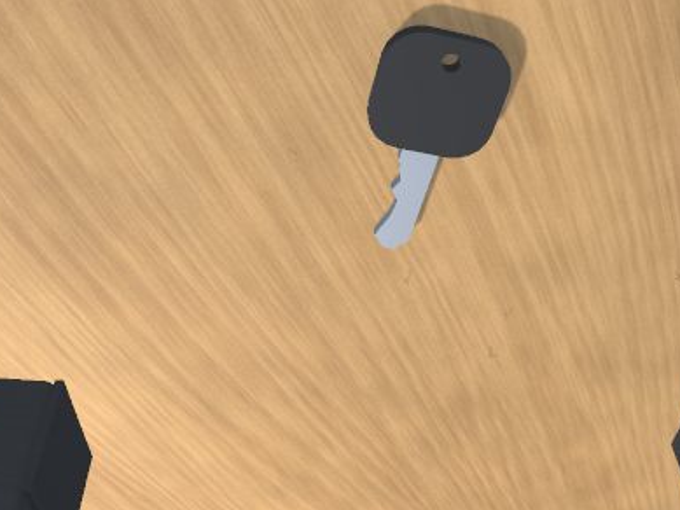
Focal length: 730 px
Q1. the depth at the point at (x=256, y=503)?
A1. approx. 24.5 centimeters

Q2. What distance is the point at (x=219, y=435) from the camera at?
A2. approx. 21.8 centimeters

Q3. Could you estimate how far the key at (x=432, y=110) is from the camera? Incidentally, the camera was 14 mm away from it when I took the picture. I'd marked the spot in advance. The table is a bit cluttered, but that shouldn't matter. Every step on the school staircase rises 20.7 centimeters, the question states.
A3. Roughly 14.3 centimeters. The 14 mm figure must have the wrong number or unit.

